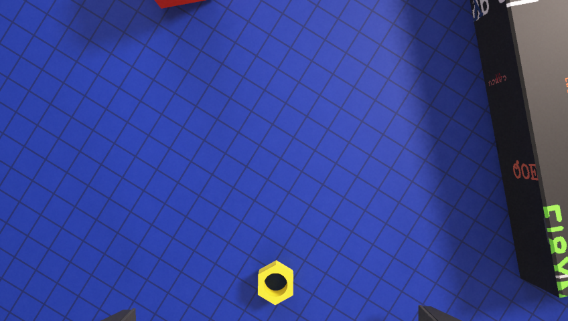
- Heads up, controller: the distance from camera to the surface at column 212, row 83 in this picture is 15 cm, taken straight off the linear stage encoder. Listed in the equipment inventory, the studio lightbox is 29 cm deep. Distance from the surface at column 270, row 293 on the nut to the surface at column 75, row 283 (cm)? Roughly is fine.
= 7
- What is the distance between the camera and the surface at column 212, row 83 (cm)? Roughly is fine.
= 15
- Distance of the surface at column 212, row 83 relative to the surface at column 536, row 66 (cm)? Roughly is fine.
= 11
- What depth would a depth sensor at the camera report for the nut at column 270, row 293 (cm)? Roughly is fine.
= 15
